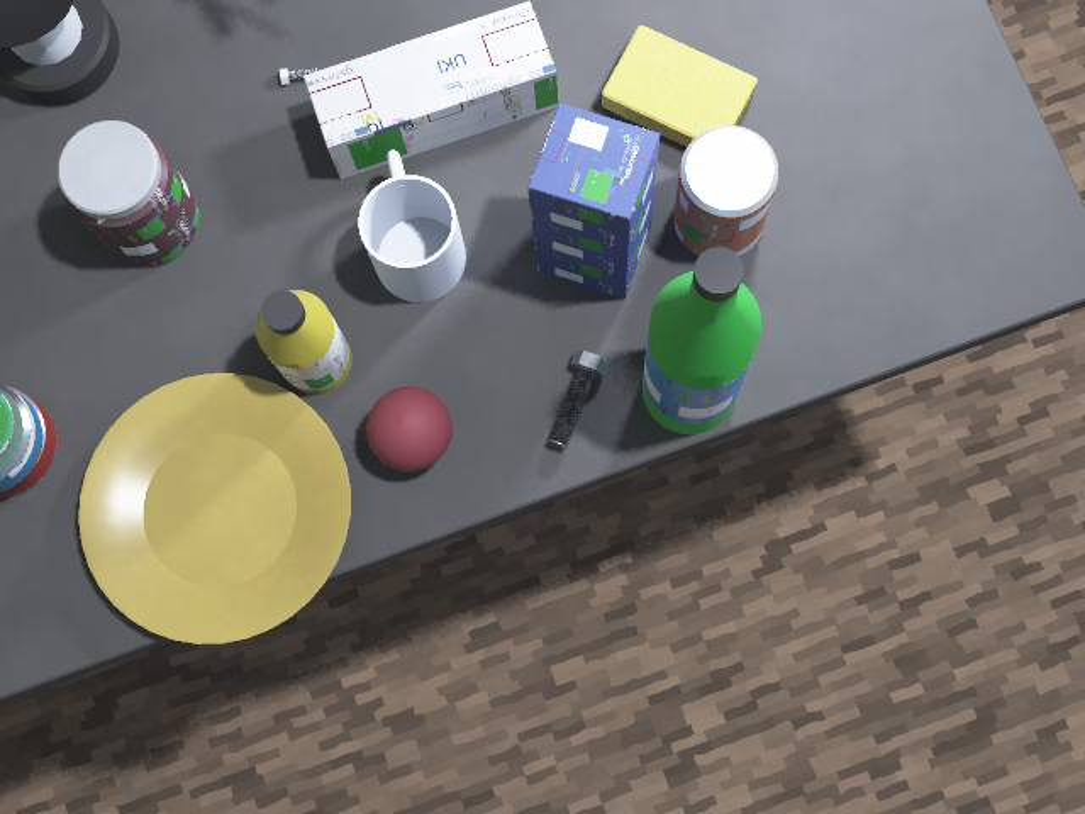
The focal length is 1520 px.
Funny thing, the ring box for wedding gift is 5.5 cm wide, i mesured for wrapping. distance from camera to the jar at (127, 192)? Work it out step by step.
Physical size ≈ 13.0 cm
Edges: (75, 134), (182, 250)
Size in the image = √((182 - 75)² + (250 - 134)²) = 158 px
Distance = focal length × physical size / size in the image = 1520 × 13.0 / 158 = 125.1 cm
